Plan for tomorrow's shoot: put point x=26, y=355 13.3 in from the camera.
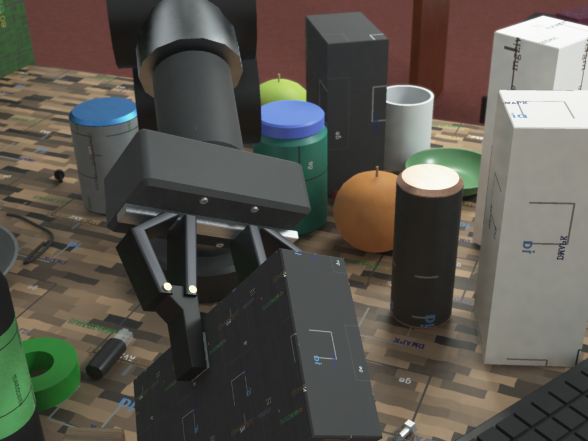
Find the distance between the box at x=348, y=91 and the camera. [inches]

32.9 in

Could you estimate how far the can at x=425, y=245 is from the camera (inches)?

25.1 in

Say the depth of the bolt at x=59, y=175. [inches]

36.9 in

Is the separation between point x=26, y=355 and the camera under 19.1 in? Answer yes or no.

no

